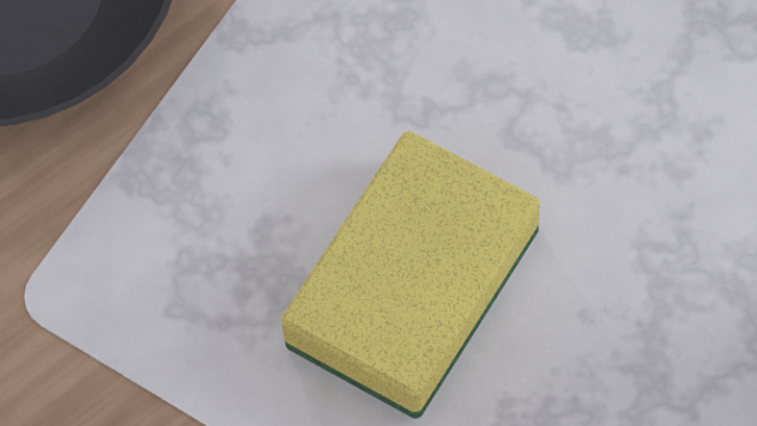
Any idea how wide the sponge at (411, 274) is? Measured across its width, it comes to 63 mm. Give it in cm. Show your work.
True size = 6.3 cm (as stated)
There's nothing to calculate: the width is 6.3 cm.
